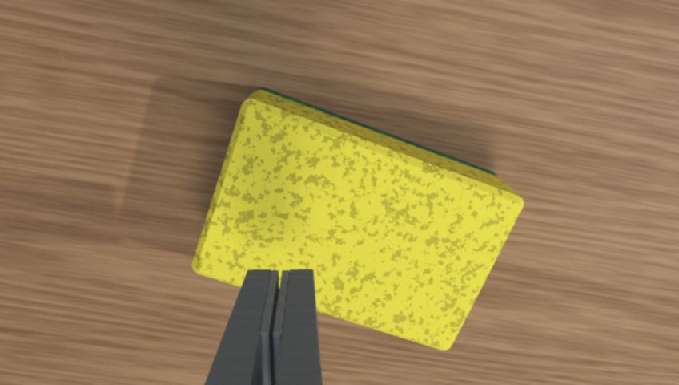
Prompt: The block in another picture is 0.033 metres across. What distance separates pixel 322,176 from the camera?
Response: ~0.158 metres

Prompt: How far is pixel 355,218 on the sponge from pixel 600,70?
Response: ~0.103 metres

